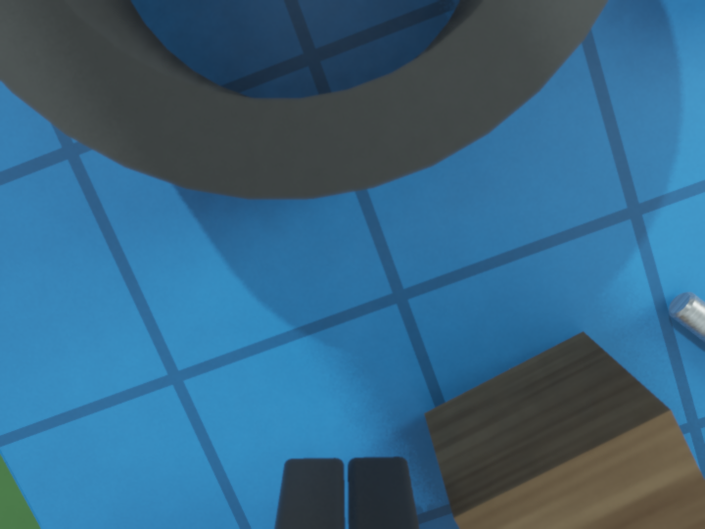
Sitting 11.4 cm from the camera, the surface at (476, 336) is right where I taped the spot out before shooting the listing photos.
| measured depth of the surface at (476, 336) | 11.4 cm |
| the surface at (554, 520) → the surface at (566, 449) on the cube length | 0.9 cm |
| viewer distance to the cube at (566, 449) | 8.8 cm |
